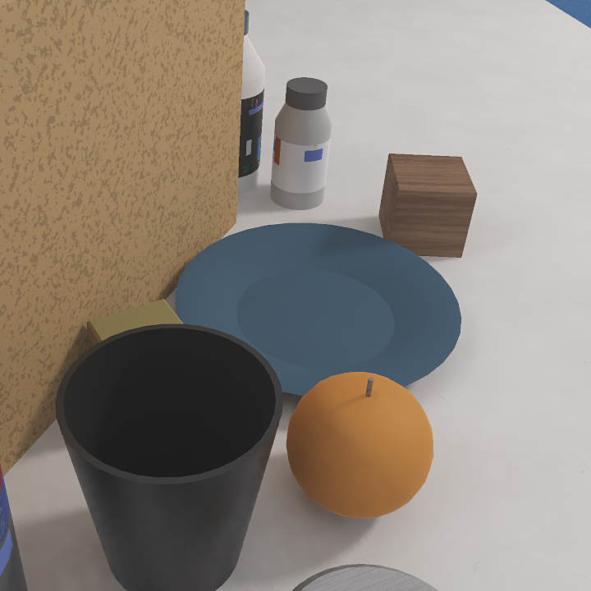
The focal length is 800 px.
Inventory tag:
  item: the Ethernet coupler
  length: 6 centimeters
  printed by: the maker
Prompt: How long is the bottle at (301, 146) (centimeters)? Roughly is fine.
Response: 10 centimeters

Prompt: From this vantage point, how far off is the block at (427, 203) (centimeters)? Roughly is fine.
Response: 55 centimeters

